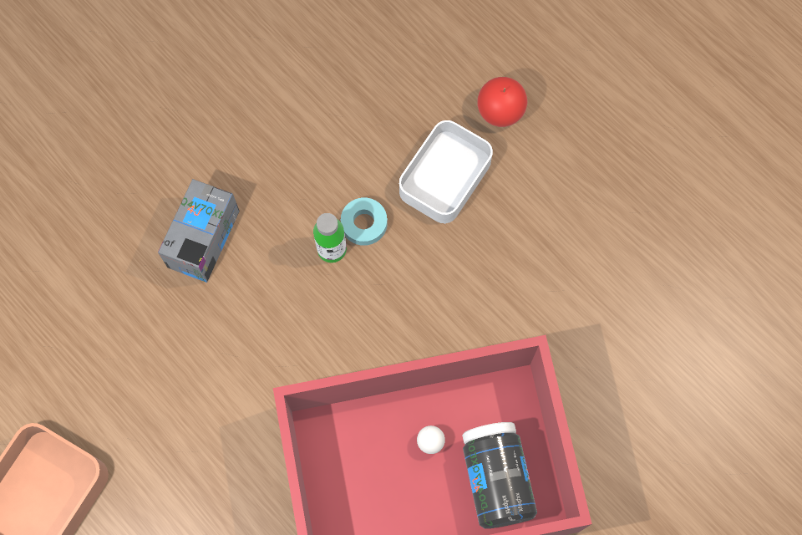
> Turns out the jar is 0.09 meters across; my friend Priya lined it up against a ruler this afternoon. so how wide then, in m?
0.09 meters.
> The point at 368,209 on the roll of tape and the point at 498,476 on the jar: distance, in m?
0.51 meters.
